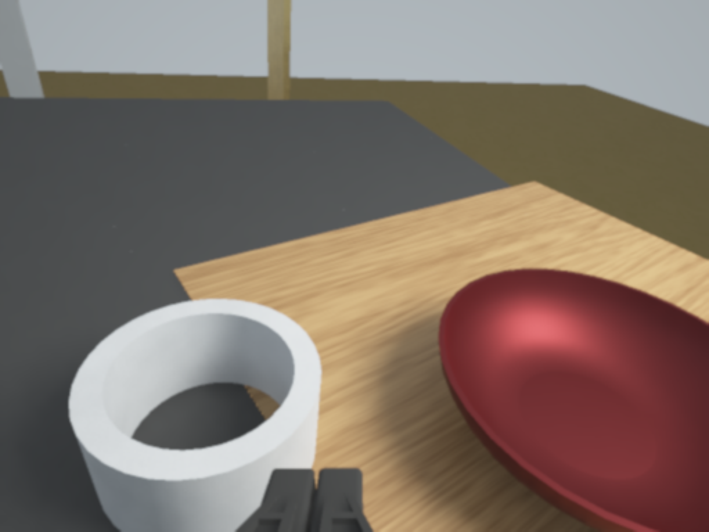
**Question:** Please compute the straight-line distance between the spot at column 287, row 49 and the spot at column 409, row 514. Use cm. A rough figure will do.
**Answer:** 269 centimetres

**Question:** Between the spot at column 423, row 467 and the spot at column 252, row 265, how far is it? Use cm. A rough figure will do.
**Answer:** 19 centimetres

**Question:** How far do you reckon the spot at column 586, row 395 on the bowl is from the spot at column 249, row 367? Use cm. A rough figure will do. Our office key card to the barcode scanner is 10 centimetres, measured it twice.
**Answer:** 19 centimetres

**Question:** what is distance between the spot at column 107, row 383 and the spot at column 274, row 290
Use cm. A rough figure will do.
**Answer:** 15 centimetres

